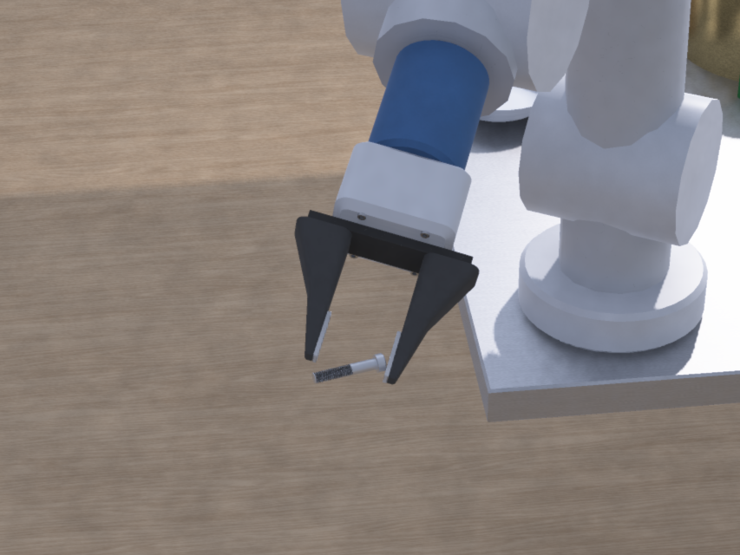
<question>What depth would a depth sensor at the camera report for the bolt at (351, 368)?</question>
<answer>853mm</answer>
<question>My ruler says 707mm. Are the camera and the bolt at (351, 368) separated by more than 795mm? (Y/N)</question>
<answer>N</answer>
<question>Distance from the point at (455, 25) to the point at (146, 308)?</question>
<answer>1375mm</answer>
